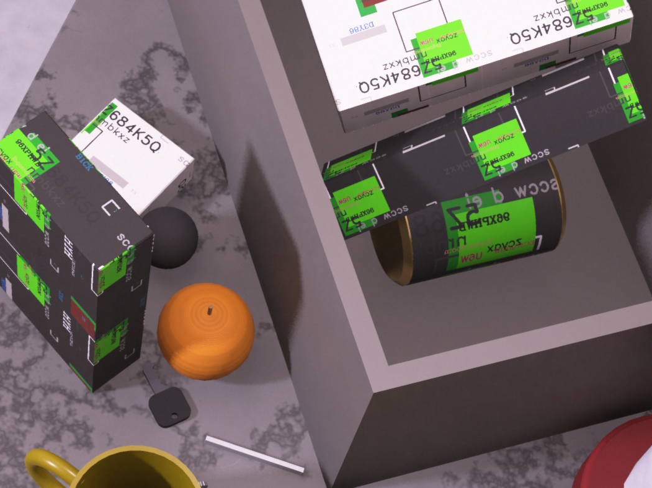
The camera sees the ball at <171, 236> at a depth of 1116 millimeters.
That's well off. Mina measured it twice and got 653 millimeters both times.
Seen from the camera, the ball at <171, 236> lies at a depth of 653 millimeters.
